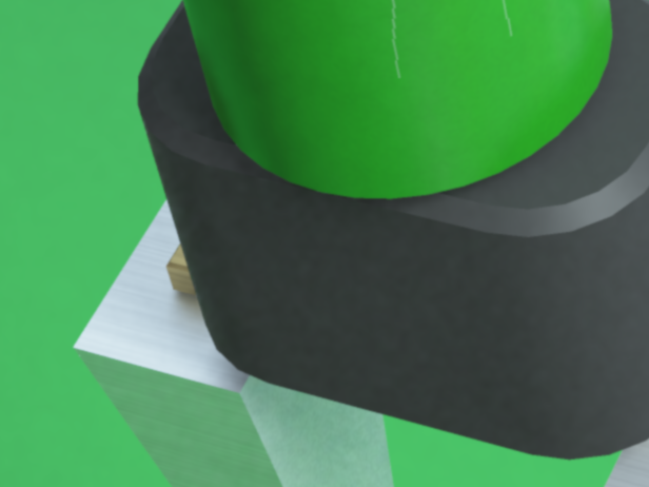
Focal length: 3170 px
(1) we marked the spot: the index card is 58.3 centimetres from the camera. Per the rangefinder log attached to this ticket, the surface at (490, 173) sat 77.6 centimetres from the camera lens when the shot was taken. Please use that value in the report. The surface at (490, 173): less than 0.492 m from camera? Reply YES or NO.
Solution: NO
